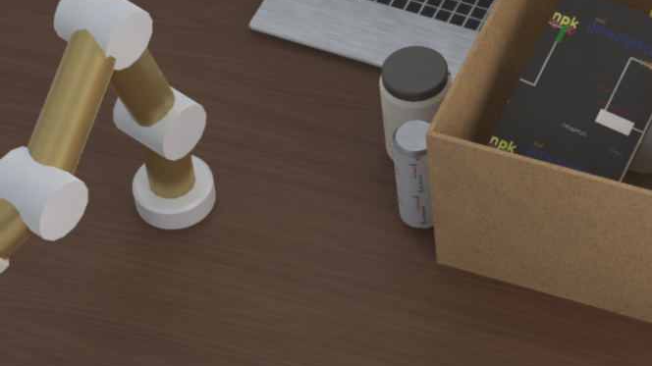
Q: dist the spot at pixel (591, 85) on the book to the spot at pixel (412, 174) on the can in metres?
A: ~0.22 m
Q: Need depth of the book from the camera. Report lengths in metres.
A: Looks like 3.31 m.
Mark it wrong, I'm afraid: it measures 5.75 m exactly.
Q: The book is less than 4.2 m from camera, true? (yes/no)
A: No.
